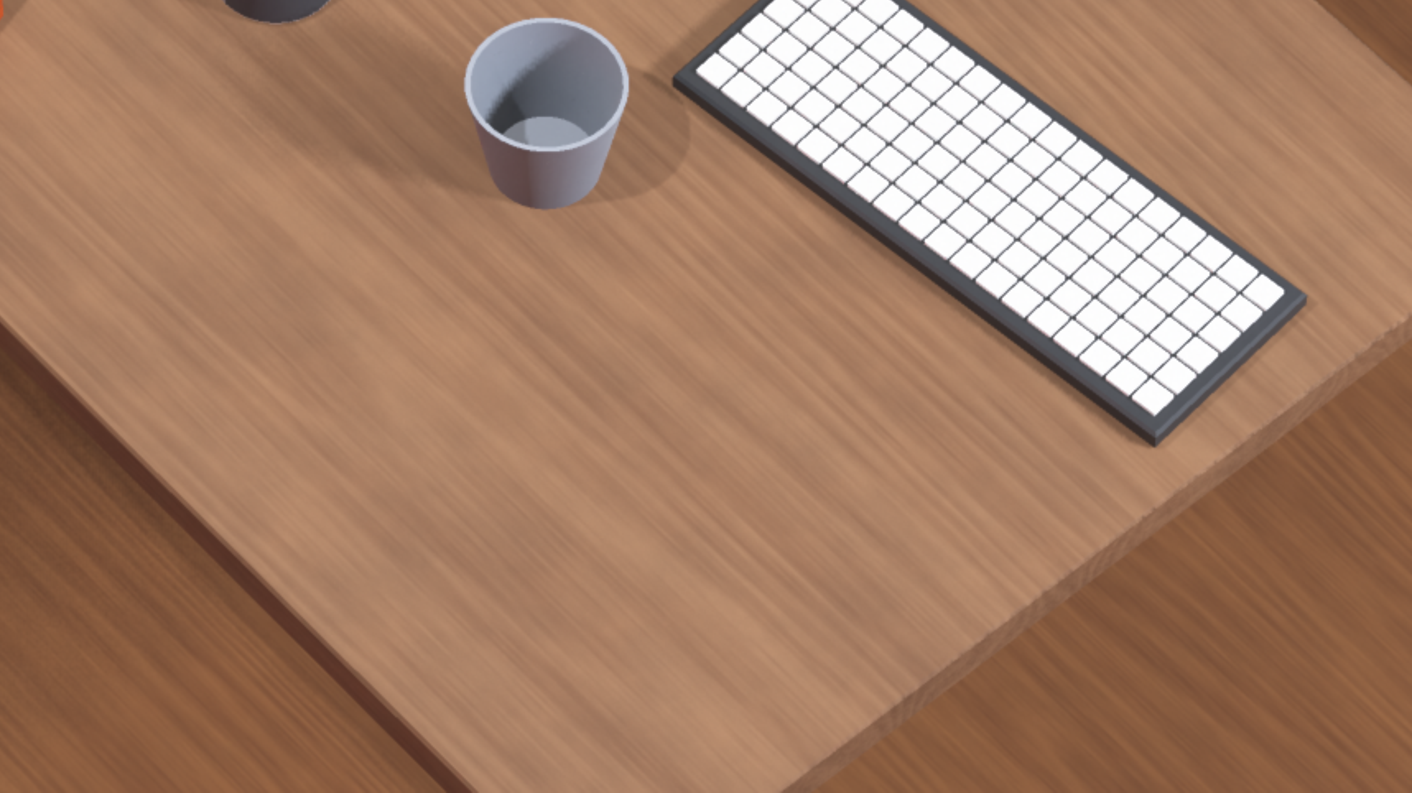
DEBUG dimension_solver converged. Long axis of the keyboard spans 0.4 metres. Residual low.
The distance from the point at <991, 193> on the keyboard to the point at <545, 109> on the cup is 0.3 metres.
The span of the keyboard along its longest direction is 0.4 metres.
